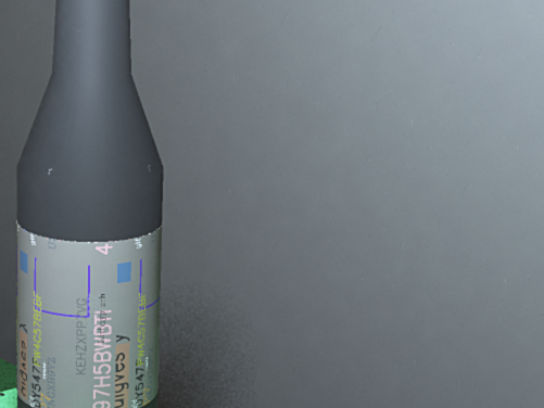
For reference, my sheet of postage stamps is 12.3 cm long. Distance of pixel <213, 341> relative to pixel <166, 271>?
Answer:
about 5.7 cm
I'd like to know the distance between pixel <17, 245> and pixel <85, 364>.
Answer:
about 5.6 cm
